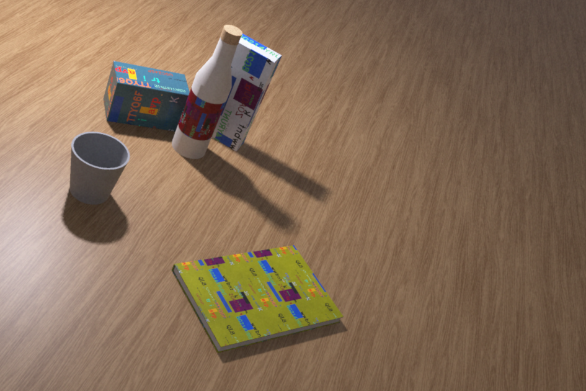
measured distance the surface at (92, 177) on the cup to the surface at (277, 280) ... 30.1 cm
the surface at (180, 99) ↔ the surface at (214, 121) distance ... 8 cm
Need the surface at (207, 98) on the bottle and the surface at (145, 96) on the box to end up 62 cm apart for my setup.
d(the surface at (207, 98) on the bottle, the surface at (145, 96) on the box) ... 11.8 cm
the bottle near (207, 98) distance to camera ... 113.1 cm
